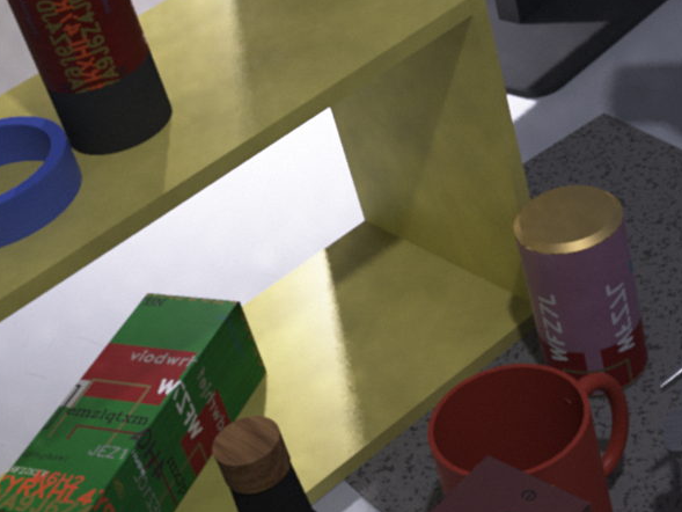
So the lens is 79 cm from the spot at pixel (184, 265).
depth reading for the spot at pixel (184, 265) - 79 cm
